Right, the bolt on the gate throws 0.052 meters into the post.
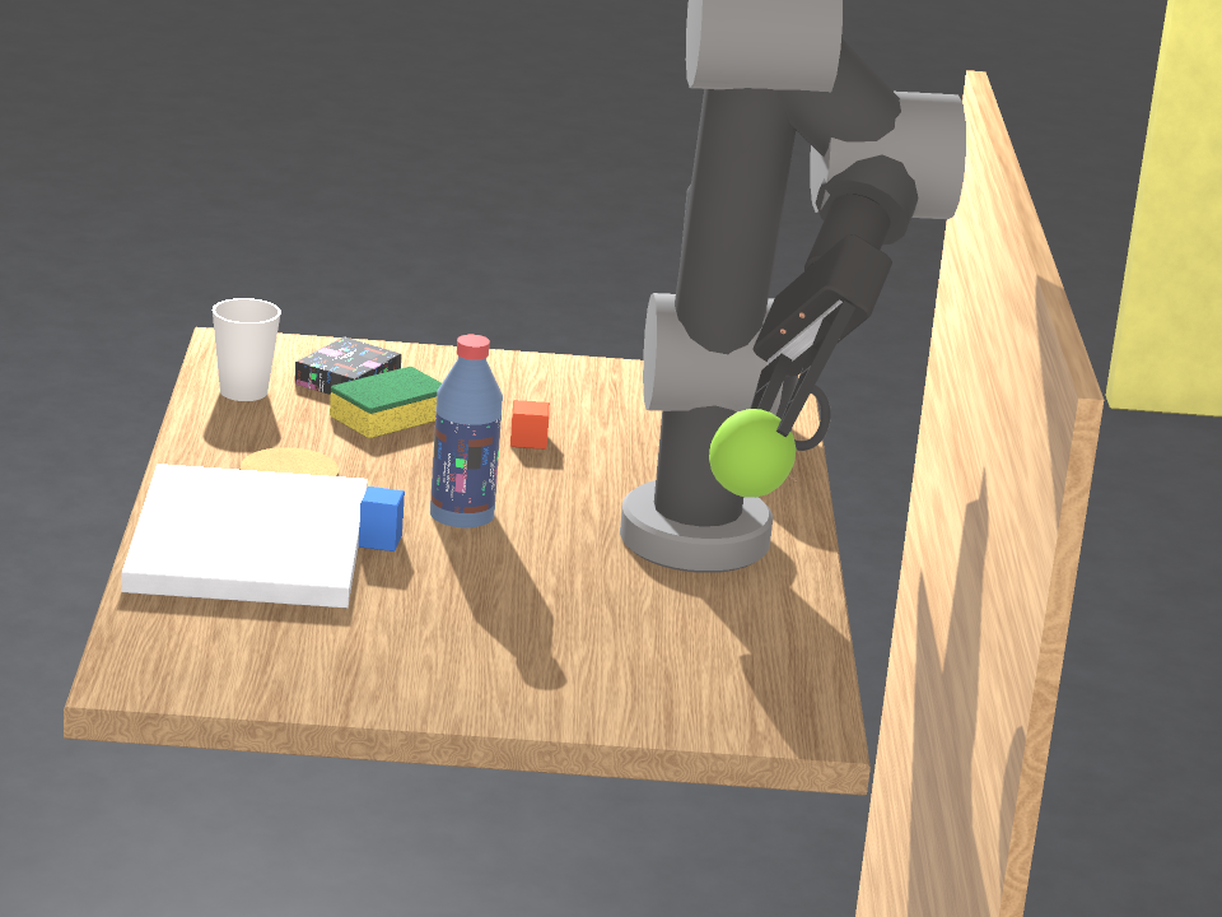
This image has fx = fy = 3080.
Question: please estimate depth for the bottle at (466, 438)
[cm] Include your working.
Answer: Physical size ≈ 5.9 cm
Endpoints: (436, 429), (499, 433)
Size in the image = √((499 − 436)² + (433 − 429)²) = 63 px
Distance from the camera = focal length × physical size / size in the image = 3080 × 5.9 / 63 = 288.4 cm
